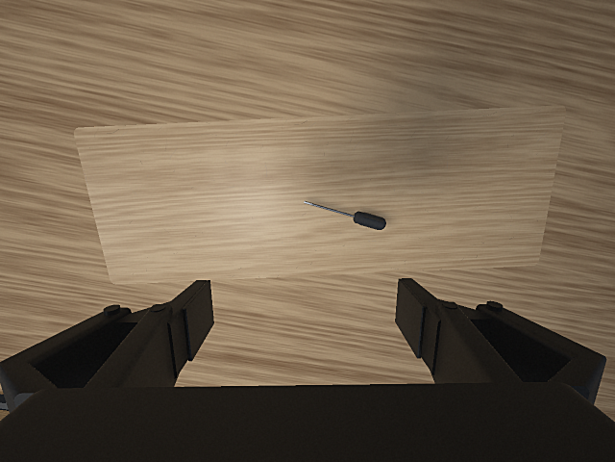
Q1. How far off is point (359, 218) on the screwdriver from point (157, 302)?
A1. about 301 millimetres

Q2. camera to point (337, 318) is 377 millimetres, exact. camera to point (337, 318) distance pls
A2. 377 millimetres

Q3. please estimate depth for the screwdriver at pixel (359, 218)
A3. about 324 millimetres

